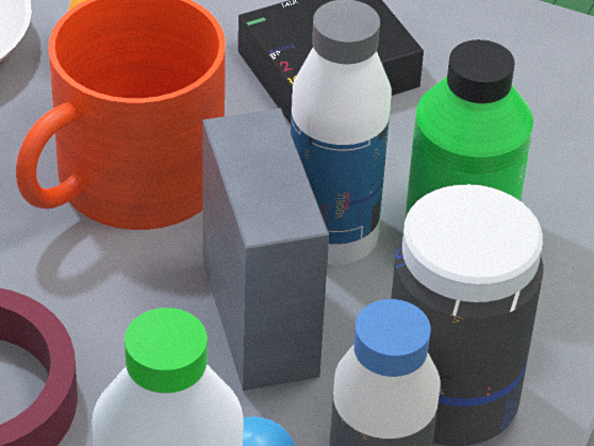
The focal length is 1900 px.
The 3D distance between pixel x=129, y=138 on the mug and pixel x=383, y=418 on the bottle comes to 21.2 cm.
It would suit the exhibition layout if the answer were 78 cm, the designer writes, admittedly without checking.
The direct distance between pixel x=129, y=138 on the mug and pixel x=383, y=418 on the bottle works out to 21.2 cm.
